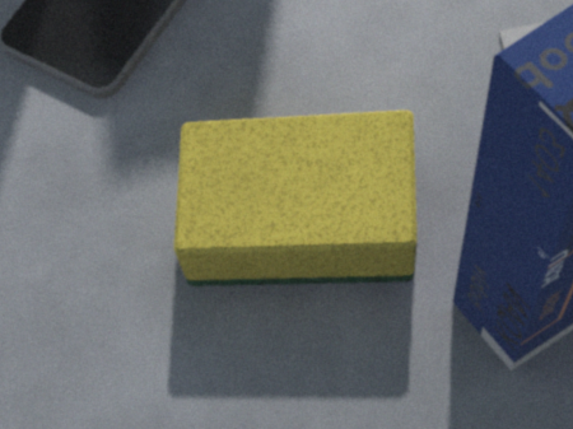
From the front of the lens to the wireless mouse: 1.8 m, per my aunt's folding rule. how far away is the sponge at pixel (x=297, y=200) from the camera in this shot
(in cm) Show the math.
Physical size ≈ 9.8 cm
Opposite edges: (177, 200), (415, 195)
Size in pixels = √((415 − 177)² + (200 − 195)²) = 238 px
Focal length ≈ 1030 px
Depth = focal length × physical size ÷ size in pixels = 1030 × 9.8 ÷ 238 = 42.4 cm
